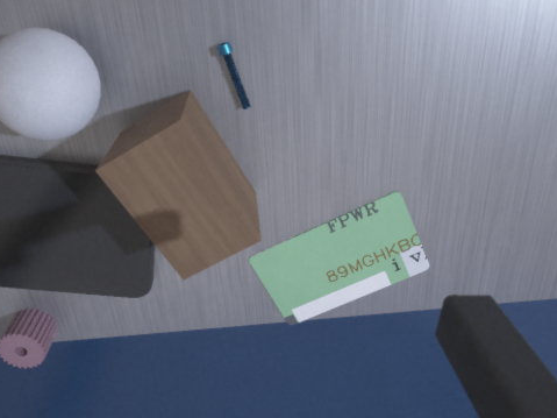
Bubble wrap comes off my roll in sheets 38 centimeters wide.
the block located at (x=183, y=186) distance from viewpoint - 17.4 centimeters
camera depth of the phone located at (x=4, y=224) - 21.6 centimeters
